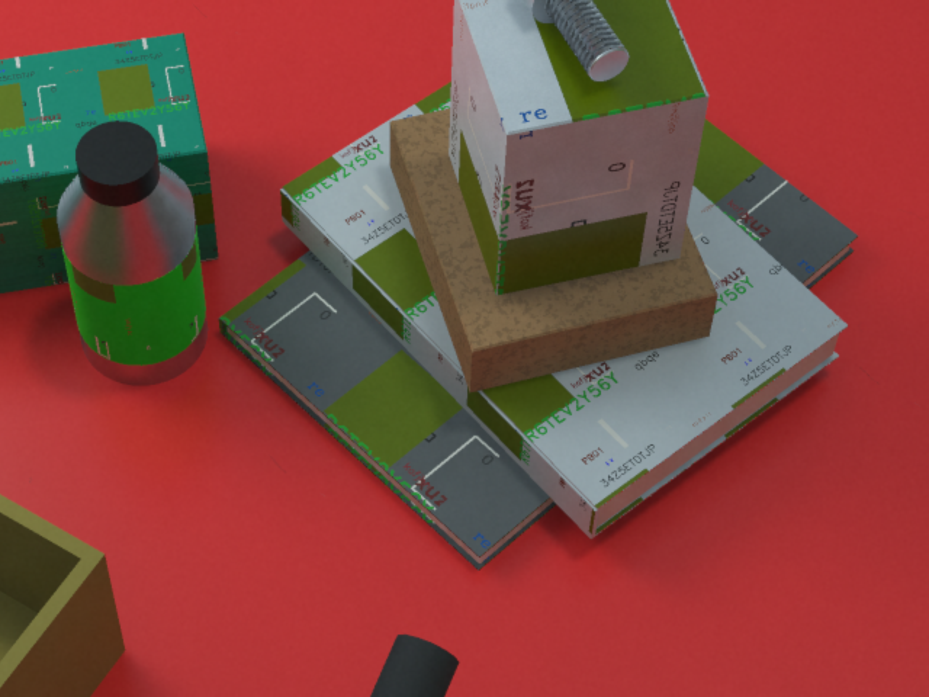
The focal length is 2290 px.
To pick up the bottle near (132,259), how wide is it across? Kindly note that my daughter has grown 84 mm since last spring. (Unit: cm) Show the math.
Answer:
Distance ~ 86.9 cm
Edges: (66, 264), (197, 242)
Size in the image = sqrt((197 - 66)**2 + (264 - 242)**2) = 133 px
Physical size = distance * size in the image / focal length = 86.9 * 133 / 2290 = 5.0 cm
